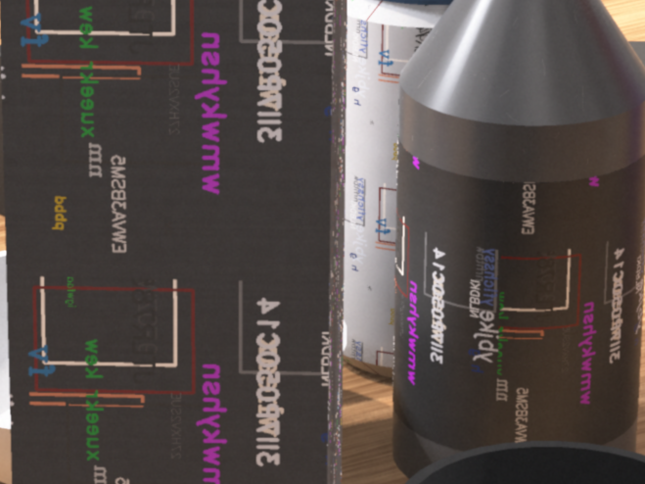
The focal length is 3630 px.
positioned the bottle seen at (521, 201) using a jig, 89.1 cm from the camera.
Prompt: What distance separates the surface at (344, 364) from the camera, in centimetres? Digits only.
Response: 100.3

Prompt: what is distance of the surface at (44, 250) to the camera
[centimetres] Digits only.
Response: 62.3

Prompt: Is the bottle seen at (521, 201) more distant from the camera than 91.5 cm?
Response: No.

